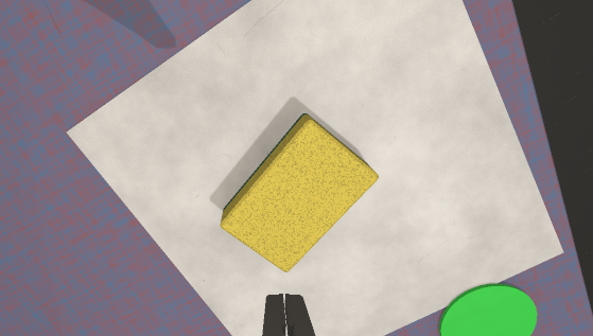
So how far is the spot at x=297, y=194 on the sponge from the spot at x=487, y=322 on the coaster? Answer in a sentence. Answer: That's roughly 242 mm.
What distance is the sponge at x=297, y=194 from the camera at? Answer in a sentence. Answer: I'd estimate 290 mm.
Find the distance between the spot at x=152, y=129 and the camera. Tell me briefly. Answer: Roughly 294 mm.
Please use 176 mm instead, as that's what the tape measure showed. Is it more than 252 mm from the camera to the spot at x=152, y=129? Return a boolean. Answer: False
